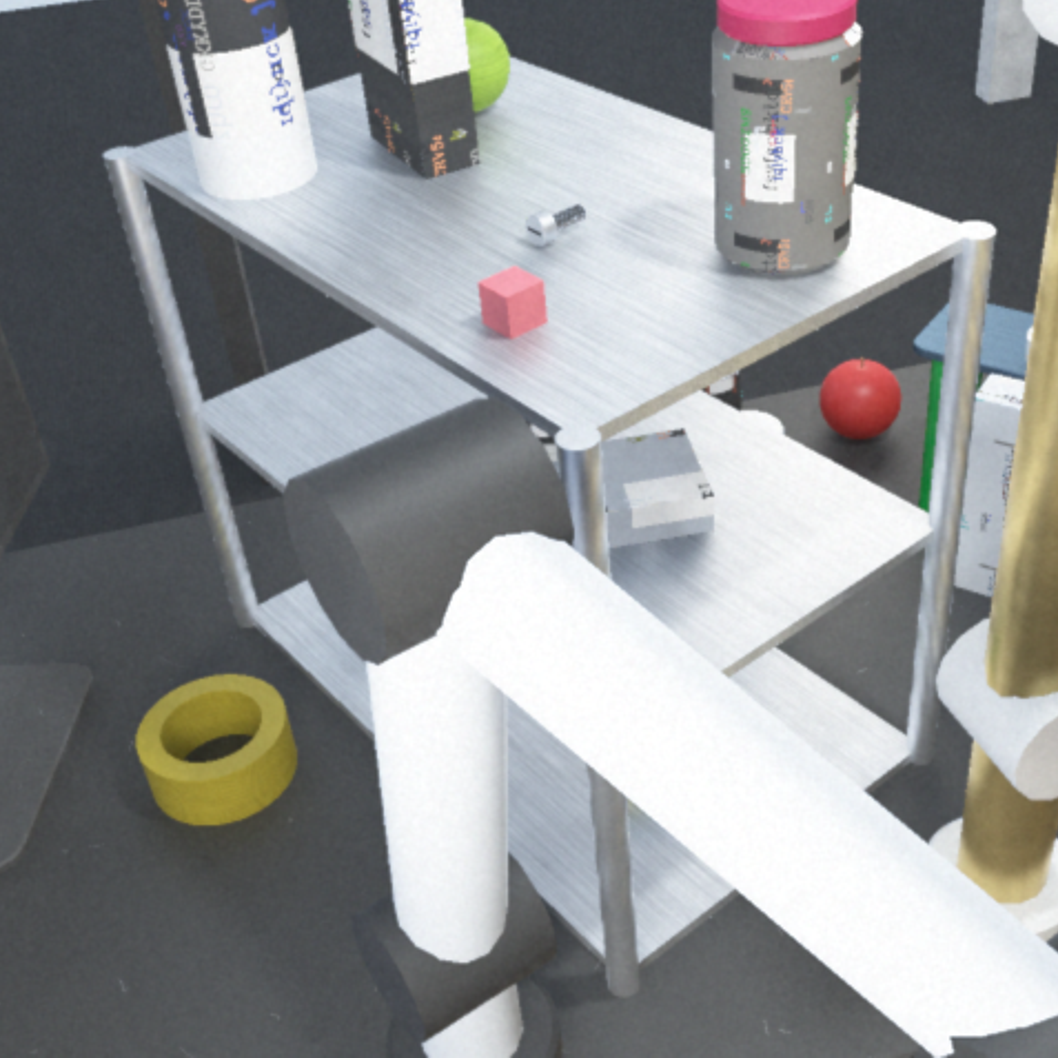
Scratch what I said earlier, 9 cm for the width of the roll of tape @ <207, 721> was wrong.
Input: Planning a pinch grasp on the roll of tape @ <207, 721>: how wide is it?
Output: That'd be about 10.7 cm.
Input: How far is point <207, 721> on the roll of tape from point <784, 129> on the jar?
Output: Around 66.3 cm.
